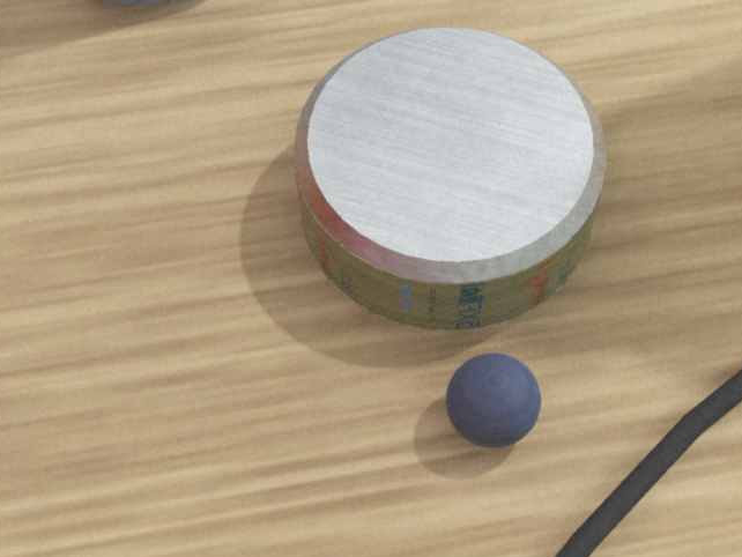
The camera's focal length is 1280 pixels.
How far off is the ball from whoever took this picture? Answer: 12.7 in.
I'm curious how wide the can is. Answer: 3.2 in.
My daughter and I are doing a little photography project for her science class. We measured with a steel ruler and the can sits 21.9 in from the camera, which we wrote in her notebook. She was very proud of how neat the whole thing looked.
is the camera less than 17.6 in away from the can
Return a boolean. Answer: False
